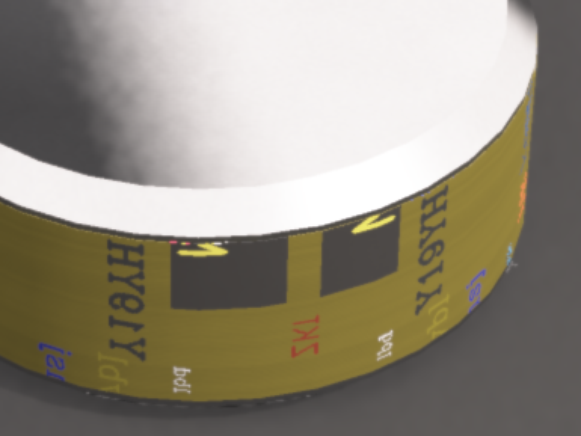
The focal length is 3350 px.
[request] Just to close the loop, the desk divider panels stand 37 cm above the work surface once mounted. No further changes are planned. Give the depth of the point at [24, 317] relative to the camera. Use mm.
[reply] 409 mm
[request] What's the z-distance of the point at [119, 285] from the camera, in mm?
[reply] 400 mm
